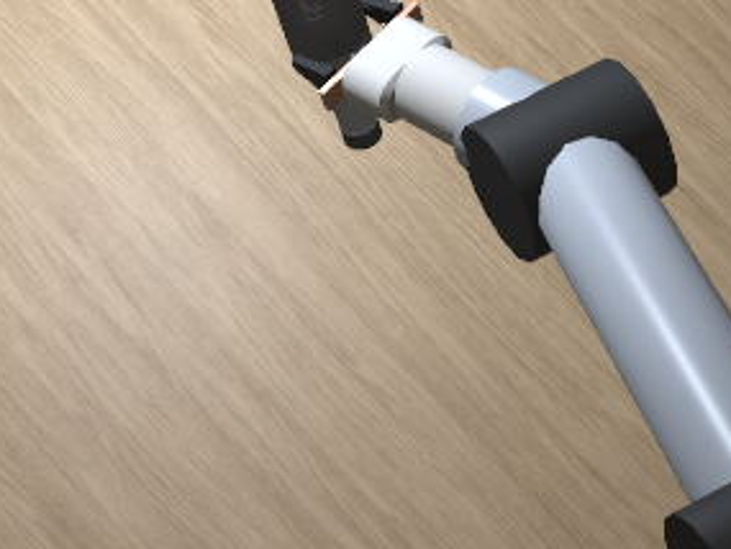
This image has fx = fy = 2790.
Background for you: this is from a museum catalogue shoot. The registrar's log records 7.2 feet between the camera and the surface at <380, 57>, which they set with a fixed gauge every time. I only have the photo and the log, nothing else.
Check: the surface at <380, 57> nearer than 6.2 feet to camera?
No
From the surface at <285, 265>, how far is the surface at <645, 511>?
1.2 feet
